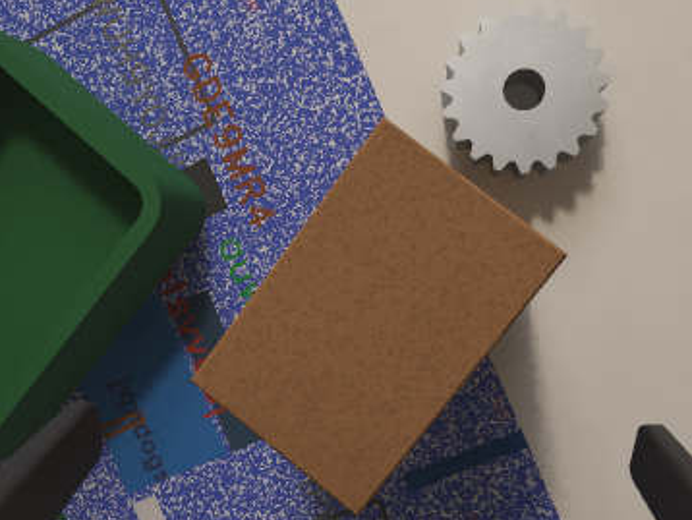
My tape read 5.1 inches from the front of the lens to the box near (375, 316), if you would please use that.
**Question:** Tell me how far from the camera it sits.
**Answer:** Depth: 5.1 inches.

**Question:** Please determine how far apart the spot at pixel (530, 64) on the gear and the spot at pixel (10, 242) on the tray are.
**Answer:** I get 8.5 inches.

